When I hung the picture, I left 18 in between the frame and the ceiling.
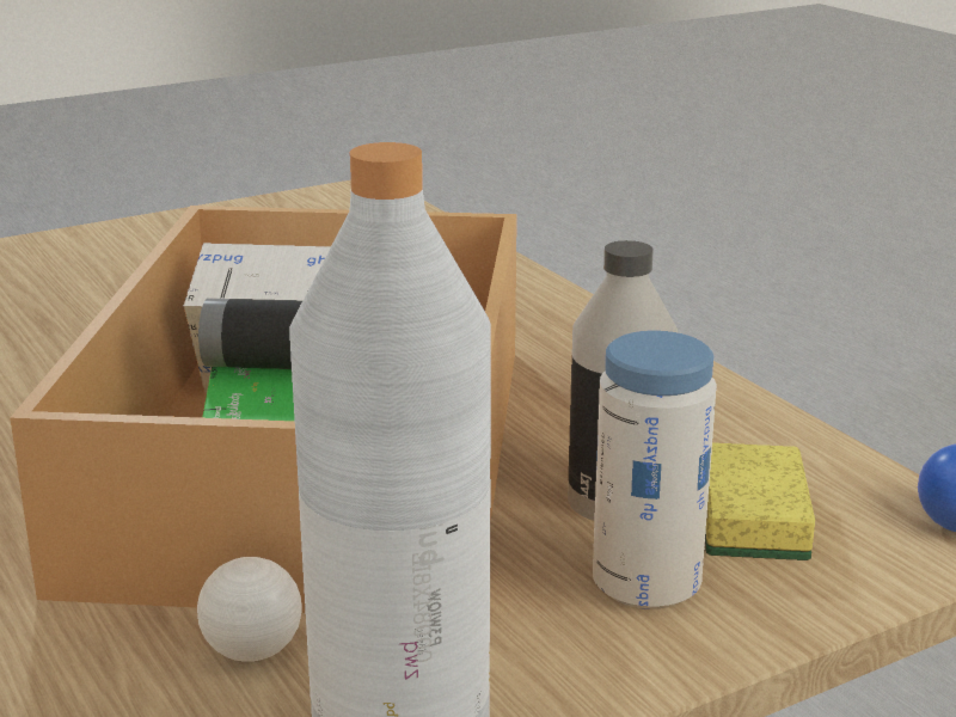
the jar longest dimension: 6 in
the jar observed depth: 31 in
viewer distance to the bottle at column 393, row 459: 24 in
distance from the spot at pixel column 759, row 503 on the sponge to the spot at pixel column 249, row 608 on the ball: 13 in
